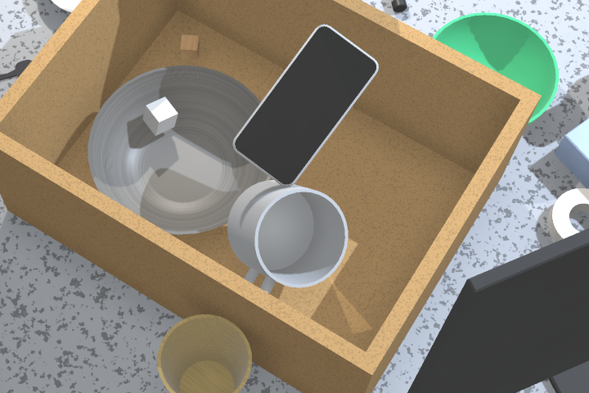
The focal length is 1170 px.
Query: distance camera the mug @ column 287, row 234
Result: 112.9 centimetres
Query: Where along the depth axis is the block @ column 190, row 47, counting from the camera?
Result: 122.9 centimetres
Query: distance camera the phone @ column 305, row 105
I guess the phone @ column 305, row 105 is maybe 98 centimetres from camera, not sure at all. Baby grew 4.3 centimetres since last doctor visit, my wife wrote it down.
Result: 105.5 centimetres
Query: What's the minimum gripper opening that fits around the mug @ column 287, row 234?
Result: 11.2 centimetres
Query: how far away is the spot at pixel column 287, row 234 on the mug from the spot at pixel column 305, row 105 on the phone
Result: 14 centimetres
